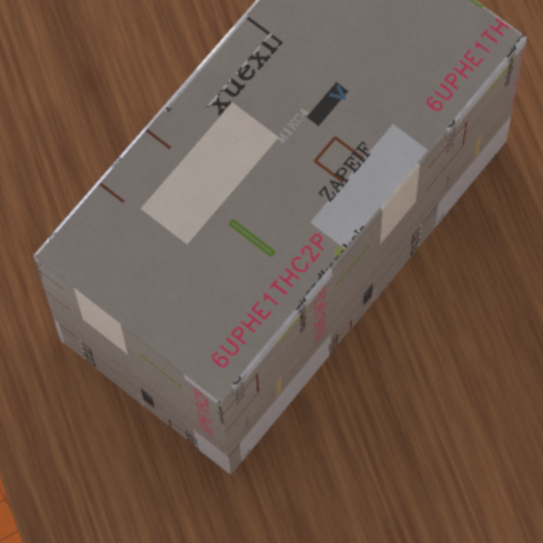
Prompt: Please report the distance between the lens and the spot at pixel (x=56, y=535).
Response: Around 29.2 inches.

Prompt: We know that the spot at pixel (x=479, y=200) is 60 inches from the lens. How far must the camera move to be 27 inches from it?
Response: That comes to 33 inches.

